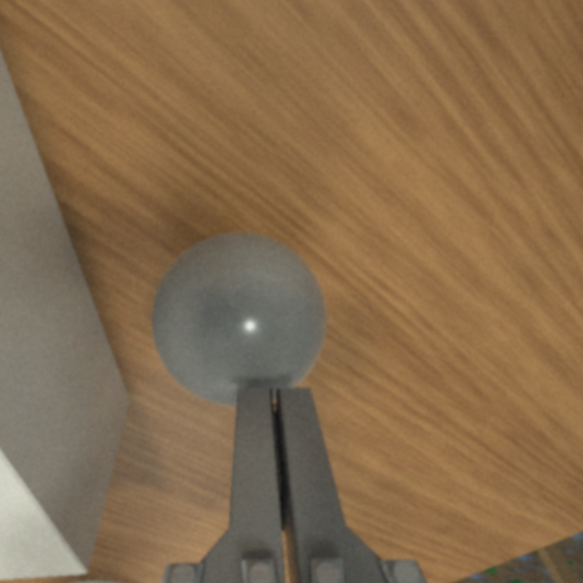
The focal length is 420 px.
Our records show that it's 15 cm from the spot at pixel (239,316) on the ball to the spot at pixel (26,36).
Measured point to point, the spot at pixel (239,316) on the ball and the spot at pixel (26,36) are 15 cm apart.
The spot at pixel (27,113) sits 18.2 cm from the camera.
